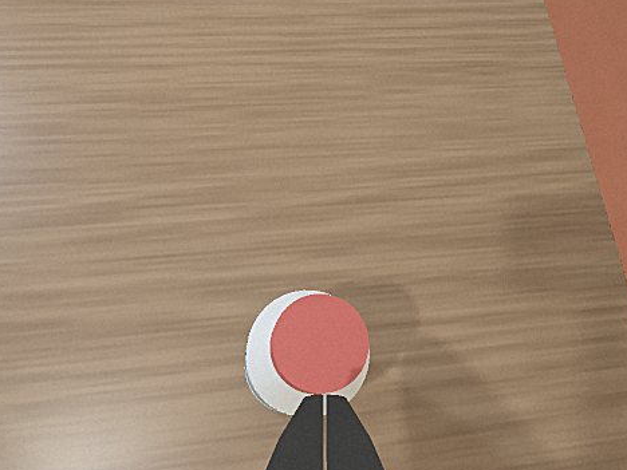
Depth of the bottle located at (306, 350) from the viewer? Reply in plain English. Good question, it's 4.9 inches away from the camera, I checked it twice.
4.9 inches from the camera.
